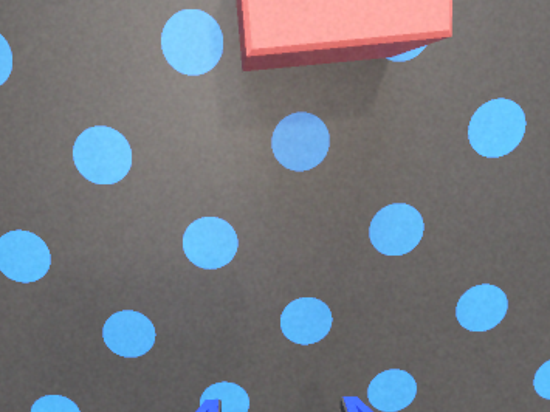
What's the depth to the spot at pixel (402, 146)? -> 15 cm
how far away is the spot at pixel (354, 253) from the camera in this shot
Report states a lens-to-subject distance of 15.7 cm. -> 15.7 cm
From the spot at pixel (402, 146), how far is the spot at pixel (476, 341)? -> 8.6 cm
